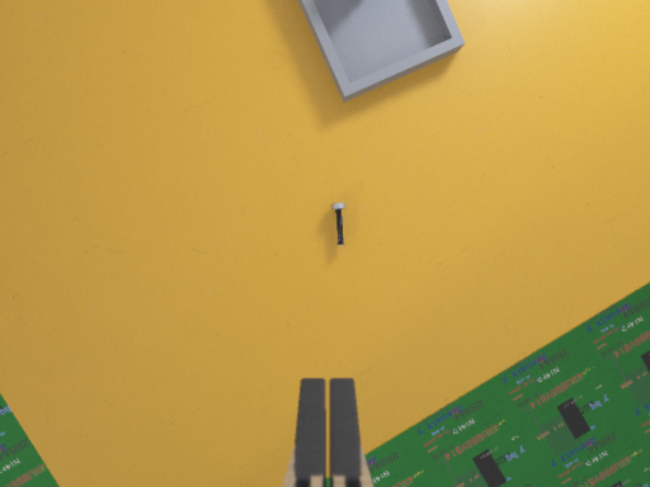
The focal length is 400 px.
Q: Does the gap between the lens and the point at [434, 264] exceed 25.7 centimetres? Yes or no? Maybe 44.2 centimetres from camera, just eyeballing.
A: Yes
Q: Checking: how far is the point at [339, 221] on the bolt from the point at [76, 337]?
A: 22 centimetres
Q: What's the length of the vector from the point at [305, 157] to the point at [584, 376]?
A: 113.8 centimetres
